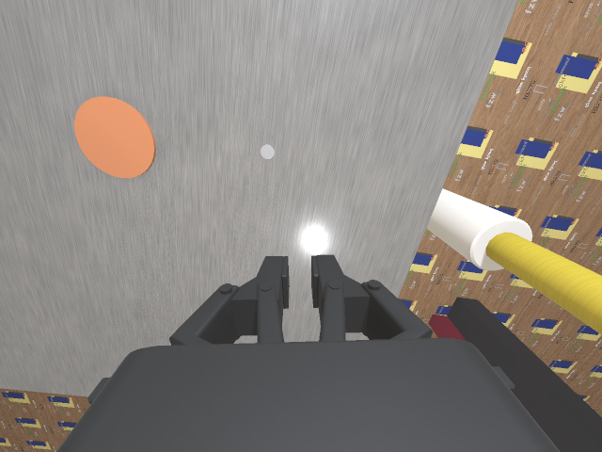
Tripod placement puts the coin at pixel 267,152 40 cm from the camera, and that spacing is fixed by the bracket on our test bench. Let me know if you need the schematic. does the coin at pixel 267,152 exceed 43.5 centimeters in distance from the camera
No.
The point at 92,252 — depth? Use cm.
It's 47.8 centimeters away.
